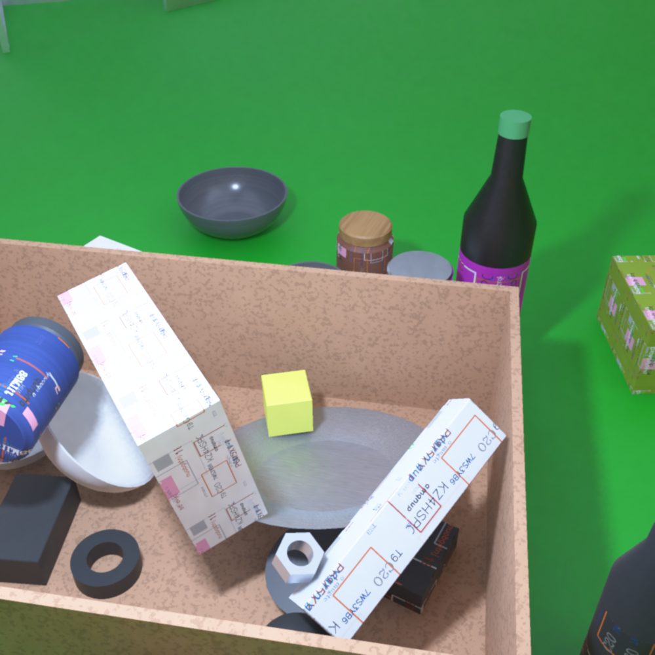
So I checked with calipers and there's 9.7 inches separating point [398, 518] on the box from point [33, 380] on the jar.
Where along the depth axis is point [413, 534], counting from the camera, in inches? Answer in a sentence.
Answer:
The camera is 19.1 inches from point [413, 534].
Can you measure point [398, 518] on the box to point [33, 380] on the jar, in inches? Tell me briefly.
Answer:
9.7 inches
